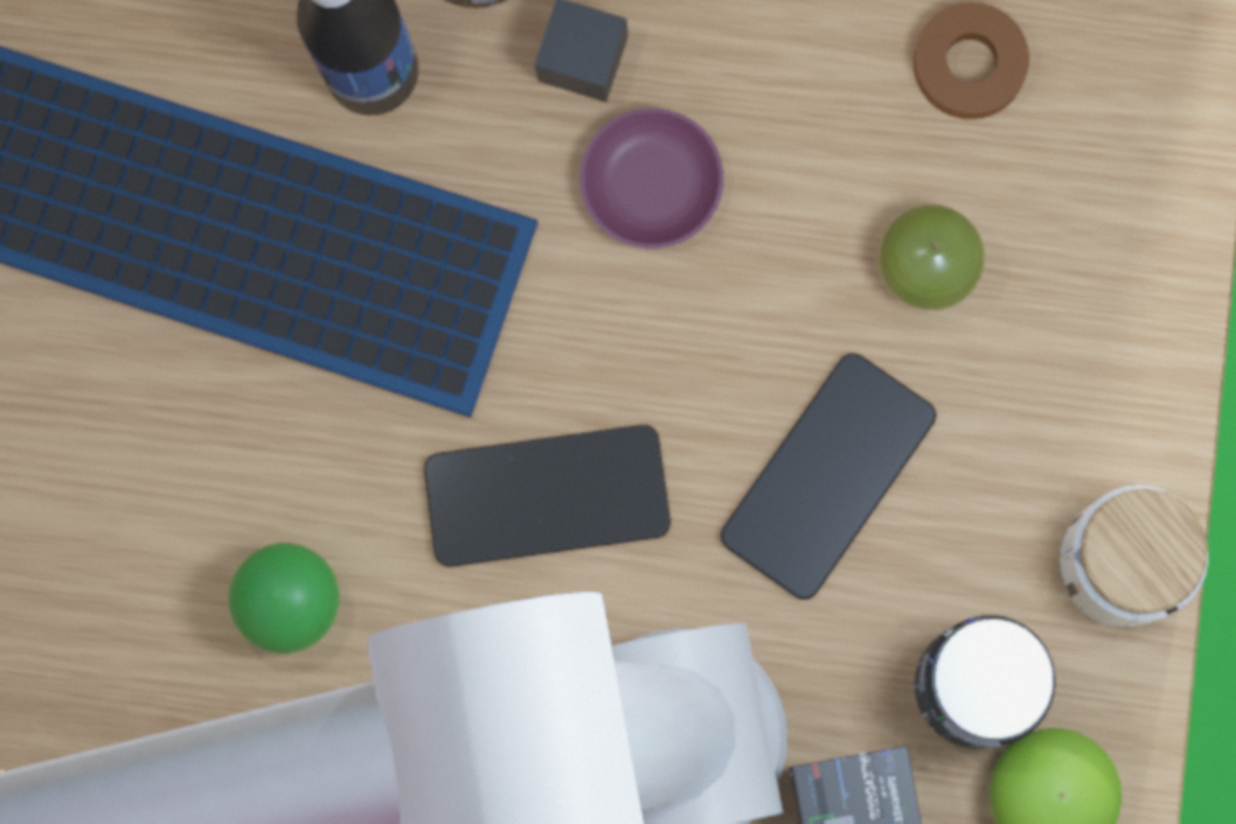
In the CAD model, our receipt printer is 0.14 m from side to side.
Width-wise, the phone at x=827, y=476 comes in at 0.07 m.
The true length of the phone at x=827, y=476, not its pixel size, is 0.15 m.
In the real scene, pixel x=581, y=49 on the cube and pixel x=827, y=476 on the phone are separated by 0.3 m, point to point.
